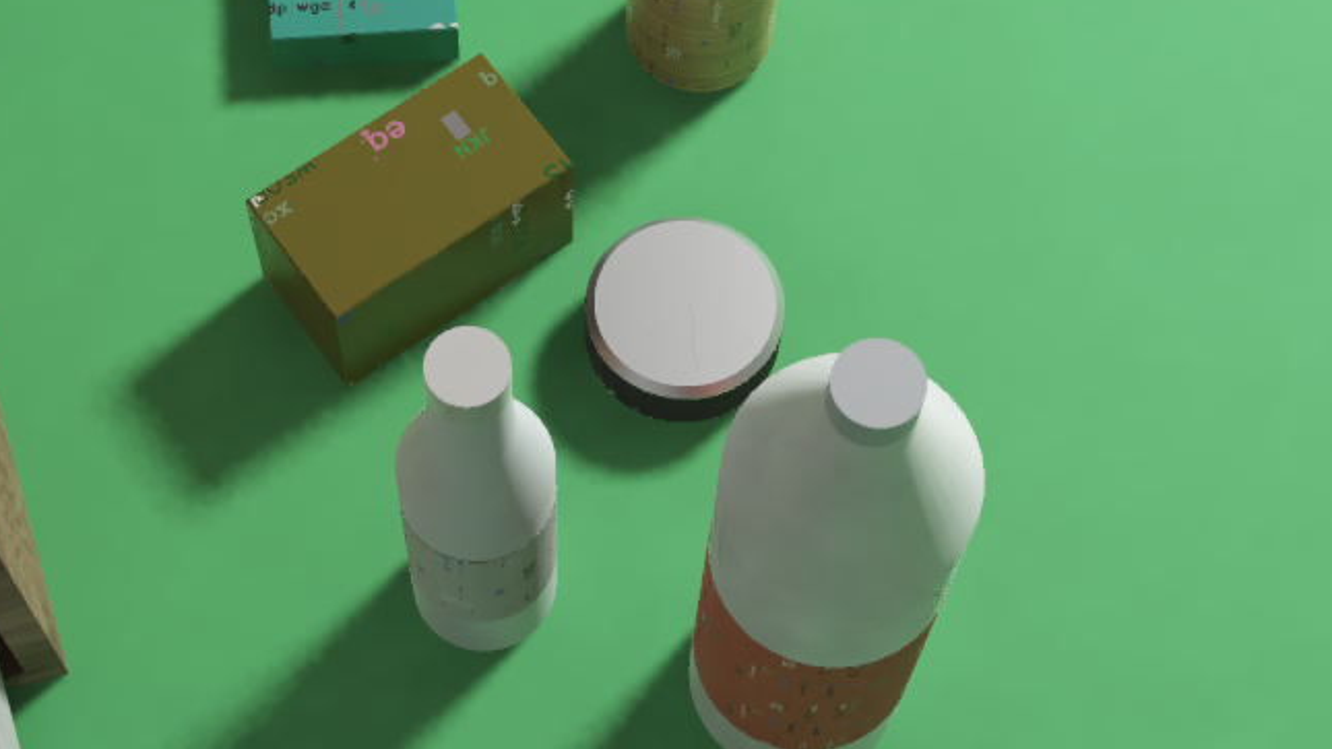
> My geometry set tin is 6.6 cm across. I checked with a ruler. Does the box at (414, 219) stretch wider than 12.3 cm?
No
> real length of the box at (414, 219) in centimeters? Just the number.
13.5
